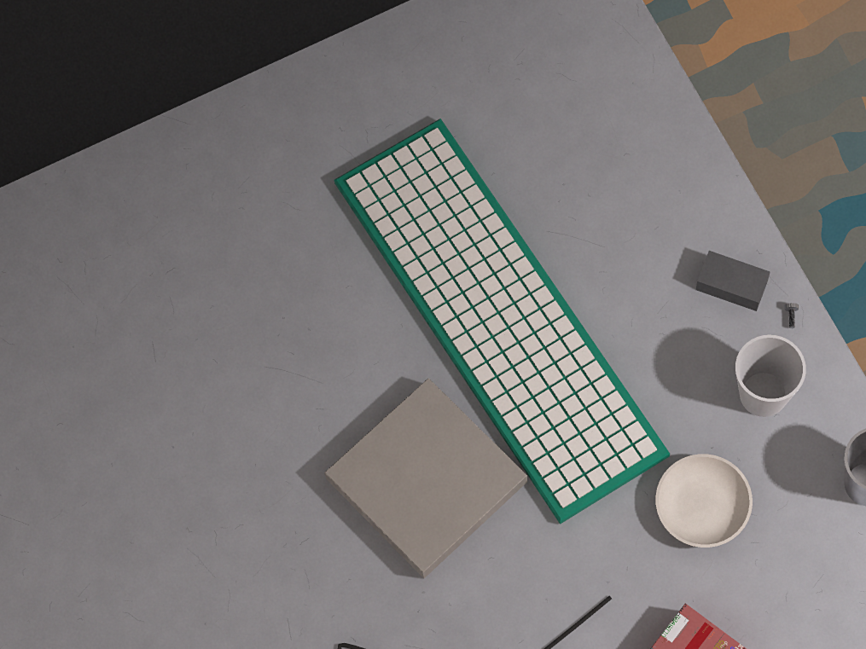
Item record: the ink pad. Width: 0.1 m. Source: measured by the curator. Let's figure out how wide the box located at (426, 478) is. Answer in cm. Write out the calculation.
Depth ≈ 238.3 cm
Opposite edges: (374, 527), (477, 427)
Size in pixels = √((477 - 374)² + (527 - 427)²) = 144 px
Focal length ≈ 2420 px
Actual size = depth · size in pixels / focal length = 238.3 · 144 / 2420 = 14.2 cm
